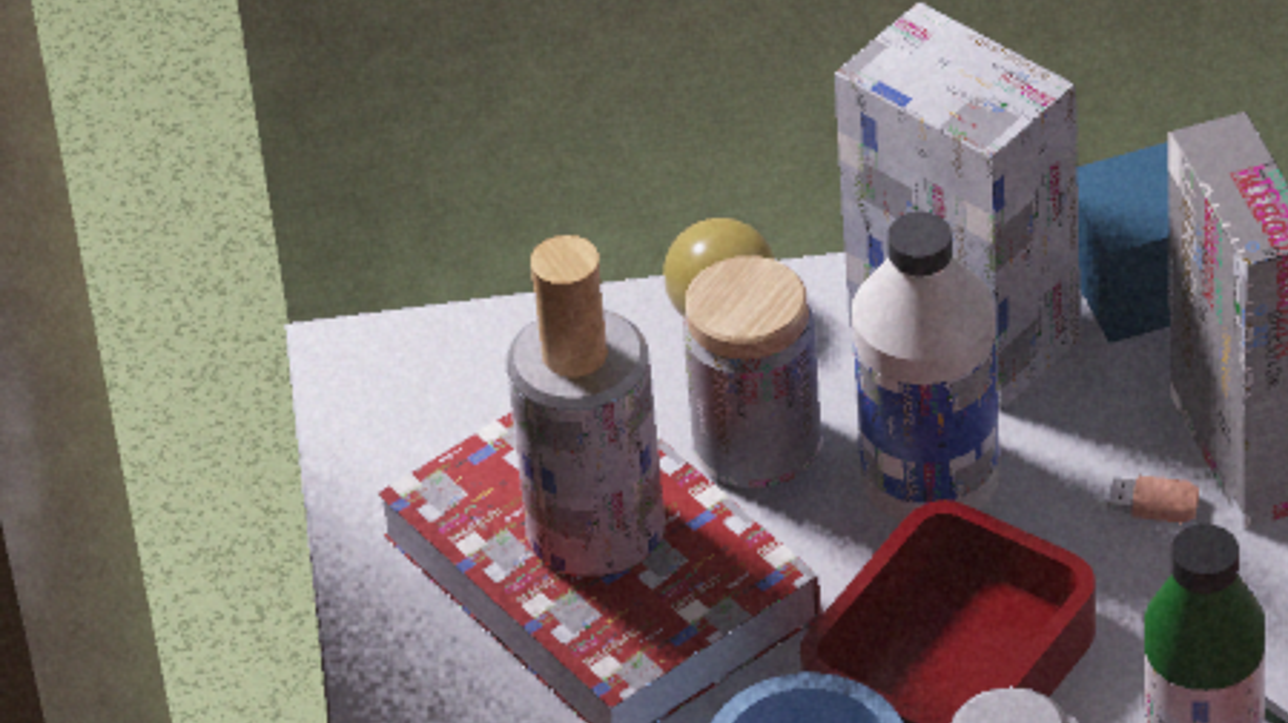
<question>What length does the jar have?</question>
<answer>Estimated 0.11 m.</answer>
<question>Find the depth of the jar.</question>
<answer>The jar sits about 2.72 m away.</answer>
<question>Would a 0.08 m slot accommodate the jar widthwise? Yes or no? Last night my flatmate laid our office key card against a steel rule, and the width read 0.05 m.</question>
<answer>yes</answer>
